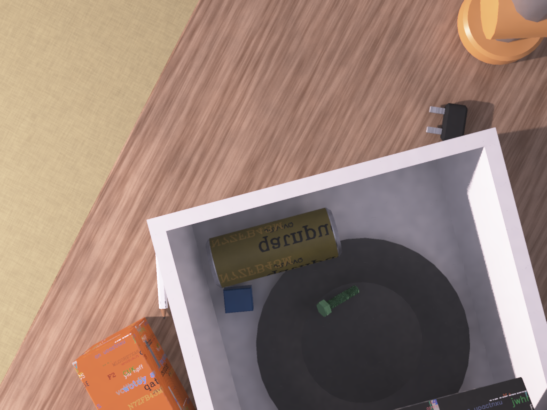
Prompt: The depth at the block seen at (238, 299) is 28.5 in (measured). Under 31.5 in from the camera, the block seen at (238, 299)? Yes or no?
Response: yes

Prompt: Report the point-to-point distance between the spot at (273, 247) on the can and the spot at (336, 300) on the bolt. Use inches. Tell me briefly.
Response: 3.1 in

